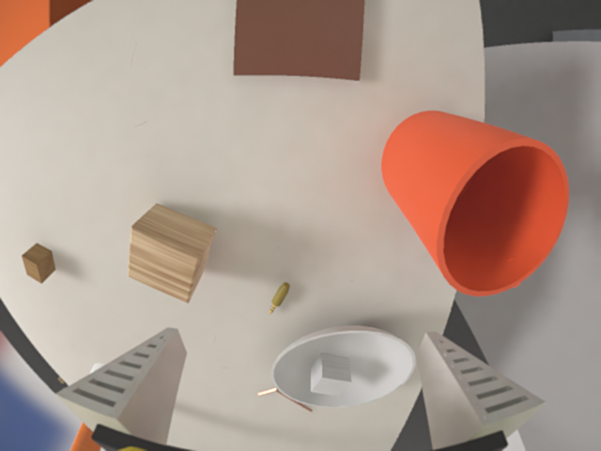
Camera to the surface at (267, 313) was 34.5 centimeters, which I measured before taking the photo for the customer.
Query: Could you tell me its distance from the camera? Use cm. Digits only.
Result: 34.5
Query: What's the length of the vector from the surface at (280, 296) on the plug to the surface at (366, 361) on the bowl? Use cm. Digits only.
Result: 18.5
